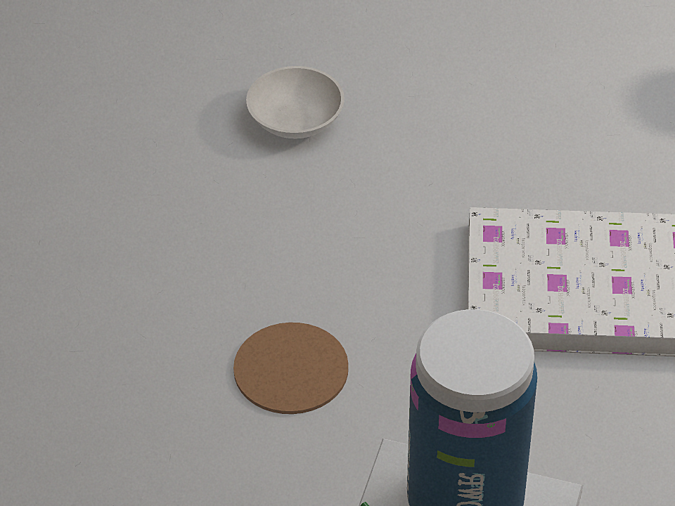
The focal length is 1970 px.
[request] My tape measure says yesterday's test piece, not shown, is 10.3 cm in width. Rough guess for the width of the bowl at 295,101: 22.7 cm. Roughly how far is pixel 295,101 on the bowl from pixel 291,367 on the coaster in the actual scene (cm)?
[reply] 32.2 cm.
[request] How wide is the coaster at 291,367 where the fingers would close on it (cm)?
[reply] 9.5 cm.
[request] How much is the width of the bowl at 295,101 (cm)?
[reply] 8.9 cm.
